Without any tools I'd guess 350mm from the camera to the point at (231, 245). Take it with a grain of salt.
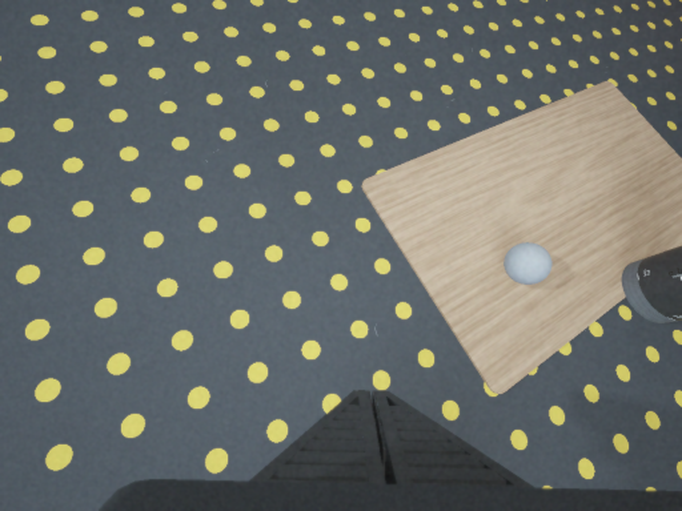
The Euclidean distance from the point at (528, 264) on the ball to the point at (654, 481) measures 187mm.
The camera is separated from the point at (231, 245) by 257mm.
